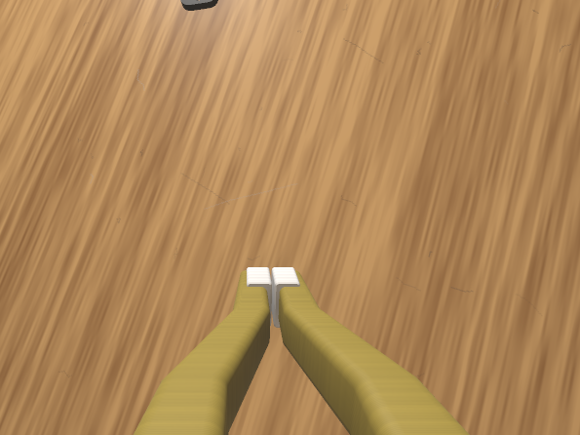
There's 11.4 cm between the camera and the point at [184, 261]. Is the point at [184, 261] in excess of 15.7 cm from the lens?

no

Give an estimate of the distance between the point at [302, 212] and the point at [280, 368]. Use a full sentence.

The Euclidean distance from the point at [302, 212] to the point at [280, 368] measures 5.1 cm.

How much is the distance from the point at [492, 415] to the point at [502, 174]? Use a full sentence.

Measured in 3D, the distance from the point at [492, 415] to the point at [502, 174] is 7.4 cm.

